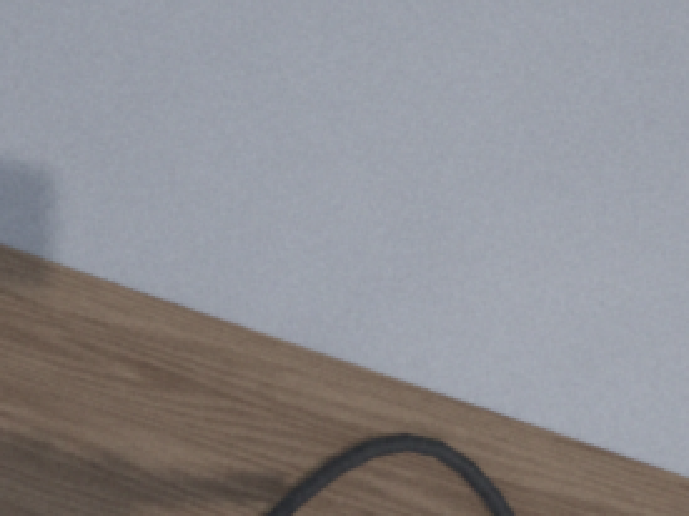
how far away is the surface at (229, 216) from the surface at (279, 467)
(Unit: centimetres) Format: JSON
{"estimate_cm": 8.3}
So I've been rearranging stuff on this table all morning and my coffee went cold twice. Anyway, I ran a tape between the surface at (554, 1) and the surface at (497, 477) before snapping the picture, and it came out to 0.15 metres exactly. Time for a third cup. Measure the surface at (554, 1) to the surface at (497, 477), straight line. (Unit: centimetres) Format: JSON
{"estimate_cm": 15}
